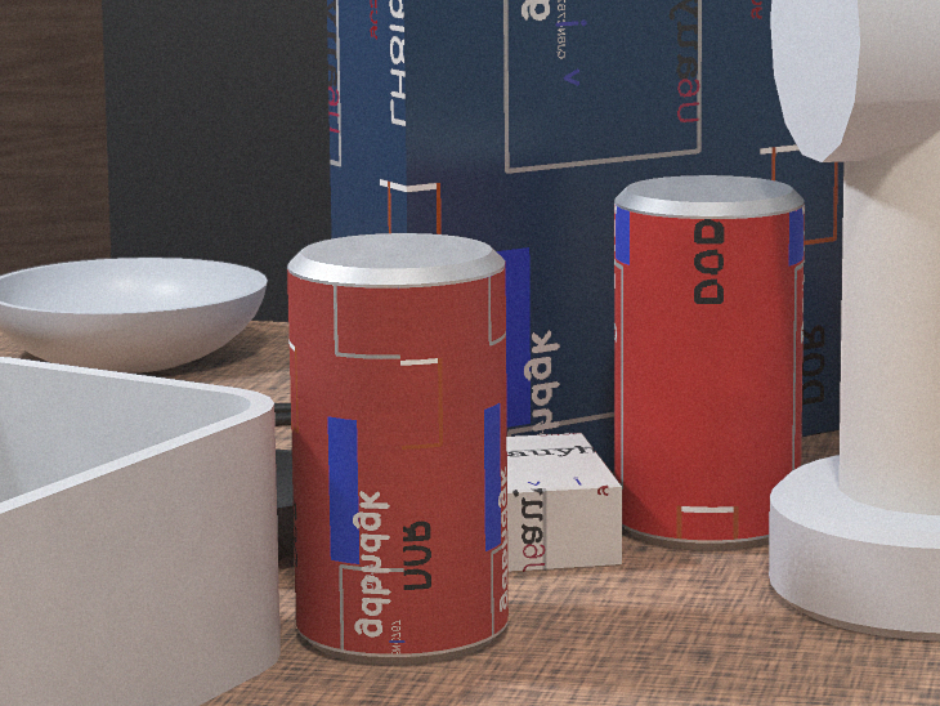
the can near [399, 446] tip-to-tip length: 5.2 inches
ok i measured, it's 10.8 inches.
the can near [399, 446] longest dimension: 10.8 inches
